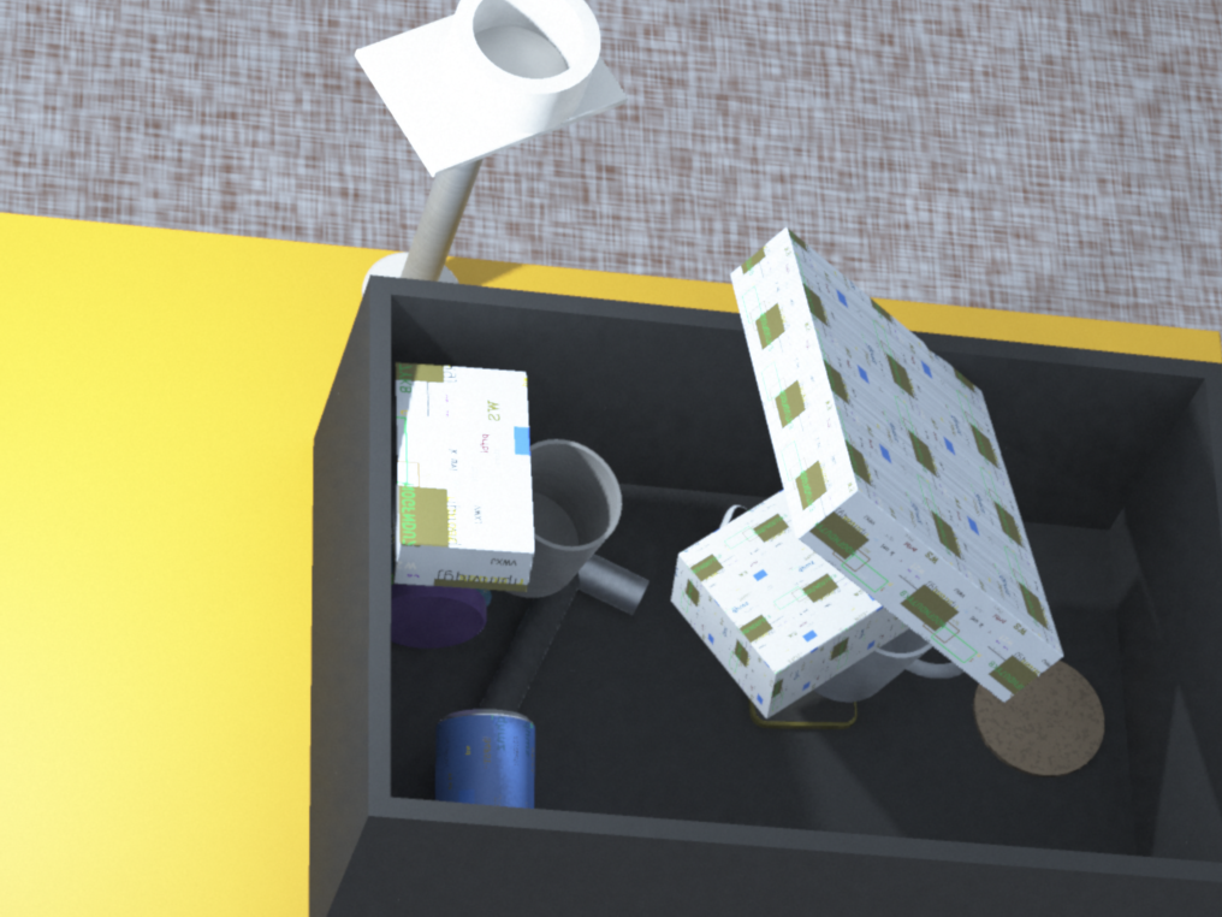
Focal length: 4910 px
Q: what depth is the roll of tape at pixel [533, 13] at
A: approx. 10.8 feet
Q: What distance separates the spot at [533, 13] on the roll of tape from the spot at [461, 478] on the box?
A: approx. 1.1 feet
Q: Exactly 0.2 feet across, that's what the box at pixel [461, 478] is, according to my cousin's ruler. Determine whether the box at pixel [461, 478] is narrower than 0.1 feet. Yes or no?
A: no
